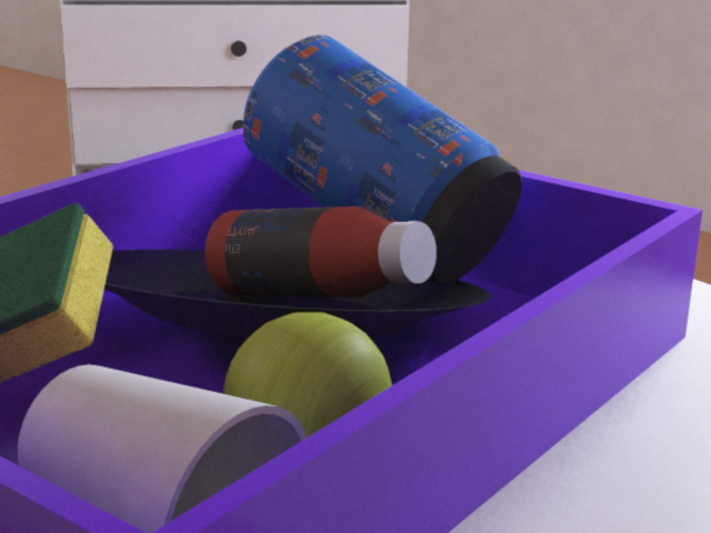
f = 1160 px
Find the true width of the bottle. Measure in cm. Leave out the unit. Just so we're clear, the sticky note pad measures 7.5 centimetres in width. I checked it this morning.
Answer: 4.5
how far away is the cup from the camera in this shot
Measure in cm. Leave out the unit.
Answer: 39.4
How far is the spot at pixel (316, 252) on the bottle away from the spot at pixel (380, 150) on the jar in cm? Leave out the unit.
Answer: 7.2
